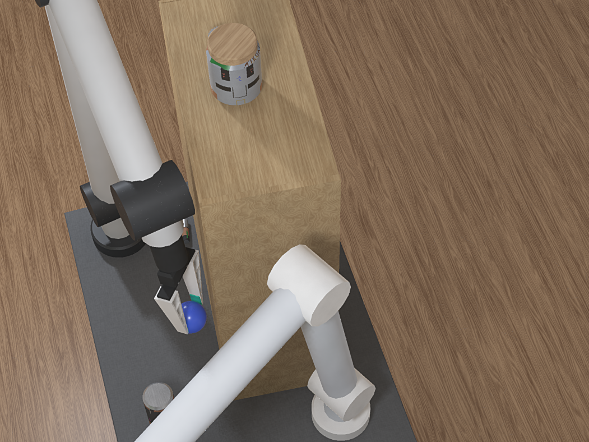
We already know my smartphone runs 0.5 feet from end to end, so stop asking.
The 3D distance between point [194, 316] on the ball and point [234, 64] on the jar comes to 1.5 feet.
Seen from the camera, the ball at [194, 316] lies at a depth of 6.4 feet.
